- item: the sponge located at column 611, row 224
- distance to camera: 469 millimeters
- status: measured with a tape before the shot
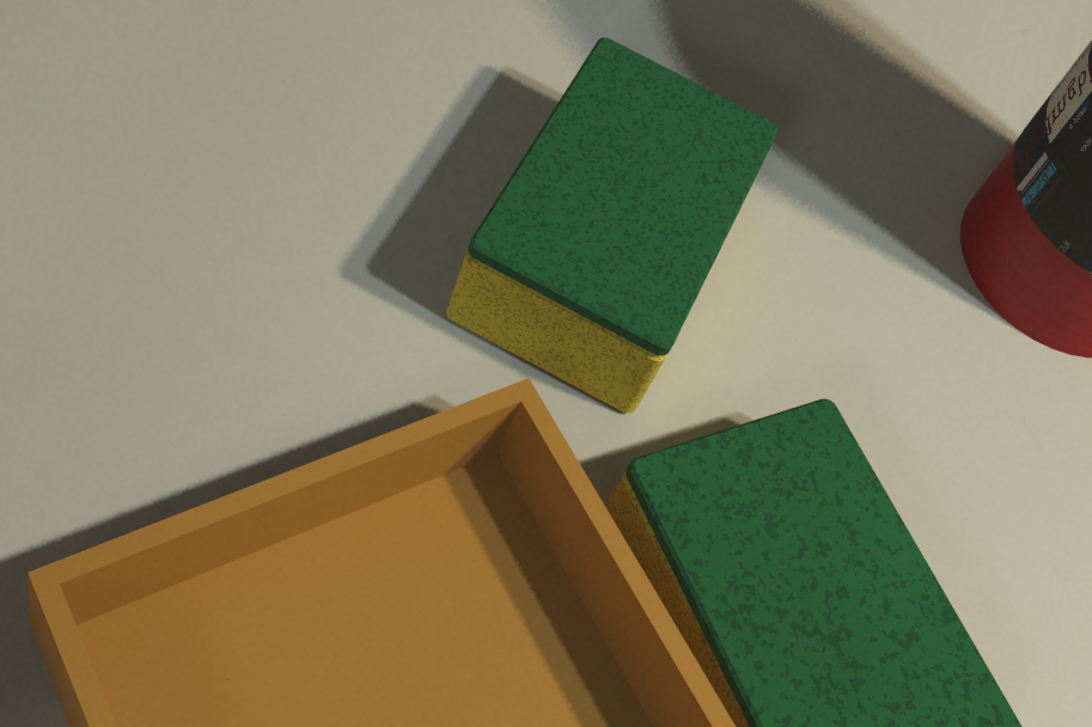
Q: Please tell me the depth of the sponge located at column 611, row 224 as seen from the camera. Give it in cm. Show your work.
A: Distance ≈ 46.9 cm (given)
Answer: 46.9 cm
